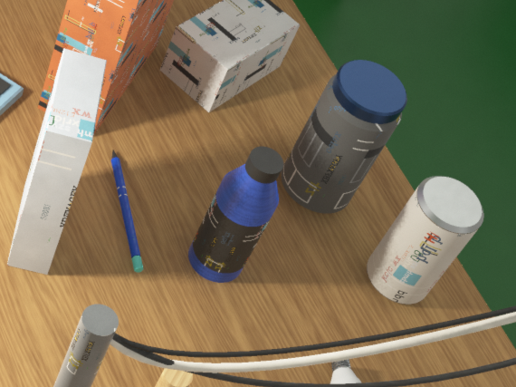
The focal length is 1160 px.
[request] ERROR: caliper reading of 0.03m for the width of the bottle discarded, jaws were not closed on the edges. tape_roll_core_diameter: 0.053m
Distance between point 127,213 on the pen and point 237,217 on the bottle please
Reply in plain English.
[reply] Approximately 0.13m.
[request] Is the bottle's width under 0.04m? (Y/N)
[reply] N
